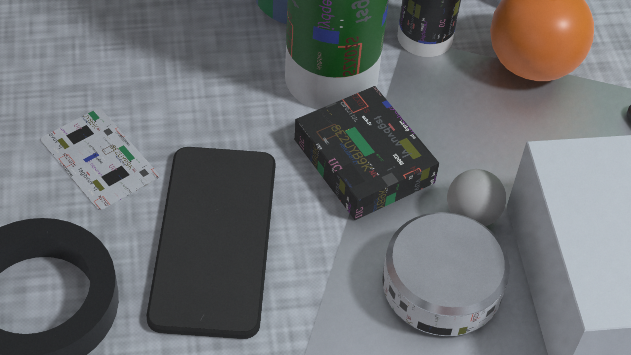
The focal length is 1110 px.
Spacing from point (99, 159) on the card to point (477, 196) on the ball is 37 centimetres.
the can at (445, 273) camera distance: 97.2 centimetres.
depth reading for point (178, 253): 101.4 centimetres.
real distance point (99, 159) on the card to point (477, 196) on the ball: 37 centimetres.
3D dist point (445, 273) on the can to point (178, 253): 24.4 centimetres.
